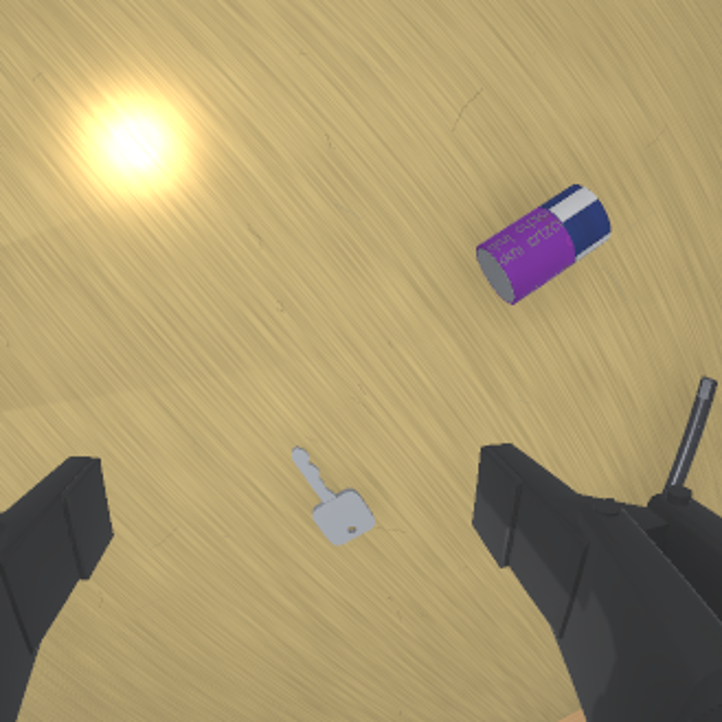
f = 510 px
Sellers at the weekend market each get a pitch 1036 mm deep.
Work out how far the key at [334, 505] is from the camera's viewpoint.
211 mm

